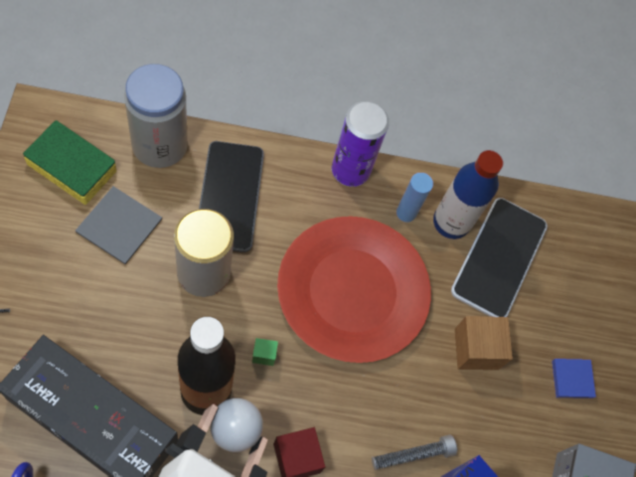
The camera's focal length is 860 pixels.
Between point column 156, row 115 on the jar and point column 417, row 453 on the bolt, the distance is 49.6 centimeters.
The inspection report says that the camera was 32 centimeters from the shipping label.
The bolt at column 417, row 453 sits 99.6 centimeters from the camera.
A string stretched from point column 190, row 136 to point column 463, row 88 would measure 137.2 centimeters.
